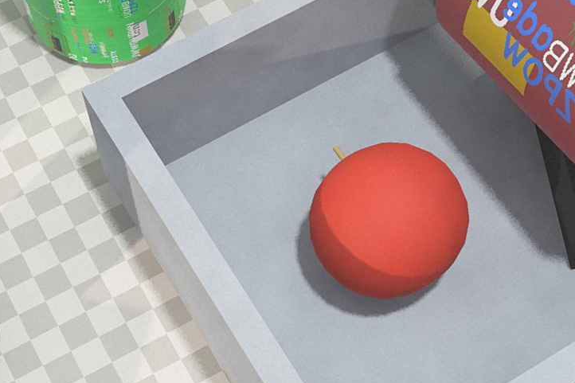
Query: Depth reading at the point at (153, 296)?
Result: 0.49 m
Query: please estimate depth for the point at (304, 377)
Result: 0.471 m
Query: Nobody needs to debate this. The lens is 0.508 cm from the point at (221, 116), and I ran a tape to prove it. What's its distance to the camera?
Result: It looks closer to 0.508 m, so I'd double-check that 0.508 cm.
